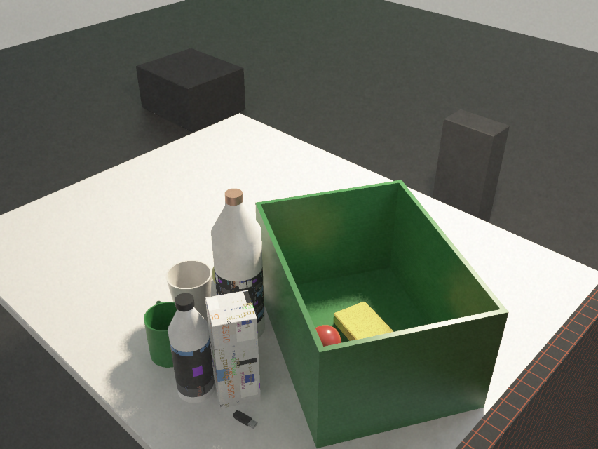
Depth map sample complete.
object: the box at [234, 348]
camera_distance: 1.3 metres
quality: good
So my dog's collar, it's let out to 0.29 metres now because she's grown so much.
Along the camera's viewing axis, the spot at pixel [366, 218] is 1.665 metres out.
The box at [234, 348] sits 1.3 metres from the camera.
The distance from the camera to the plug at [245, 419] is 1.357 metres.
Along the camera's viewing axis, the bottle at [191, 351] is 1.314 metres out.
